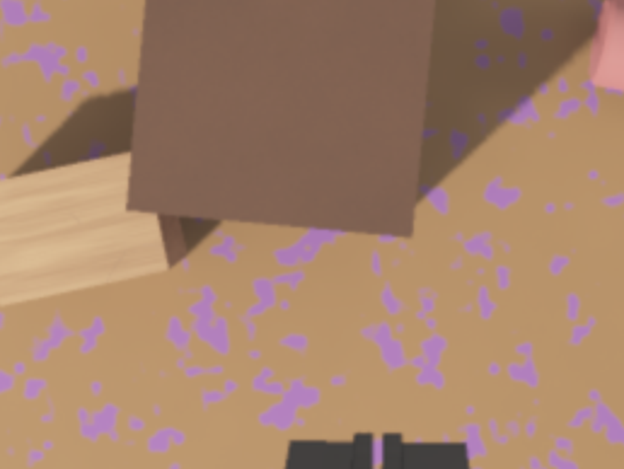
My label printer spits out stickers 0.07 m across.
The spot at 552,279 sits 0.26 m from the camera.
